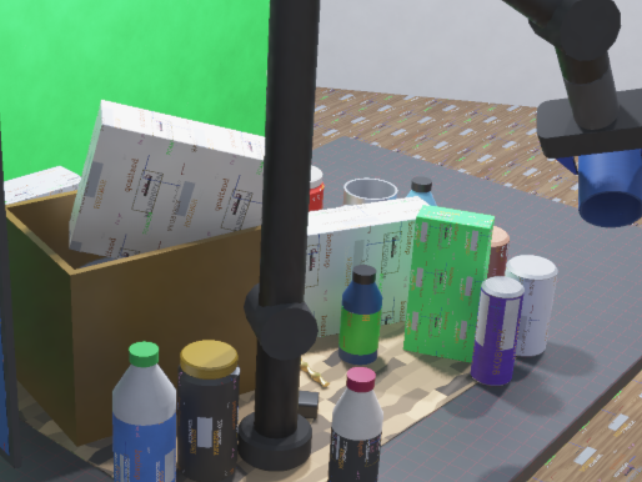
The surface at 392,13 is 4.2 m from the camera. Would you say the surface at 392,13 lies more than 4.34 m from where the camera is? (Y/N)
N
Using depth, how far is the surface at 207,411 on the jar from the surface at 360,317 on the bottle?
Straight line: 0.31 m.
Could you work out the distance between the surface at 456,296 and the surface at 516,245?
It comes to 0.38 m.
